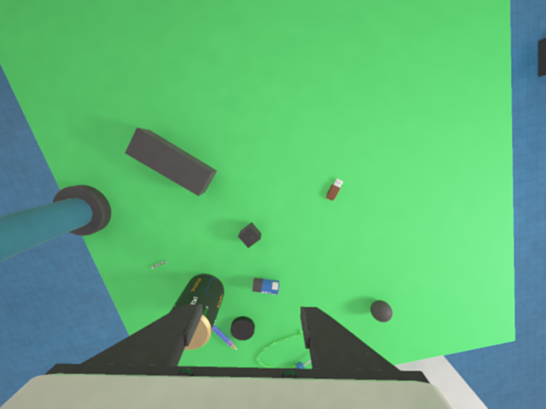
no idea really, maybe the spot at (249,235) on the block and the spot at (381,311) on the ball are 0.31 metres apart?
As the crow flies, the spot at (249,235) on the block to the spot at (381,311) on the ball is 0.29 metres.
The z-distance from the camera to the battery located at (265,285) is 0.42 metres.
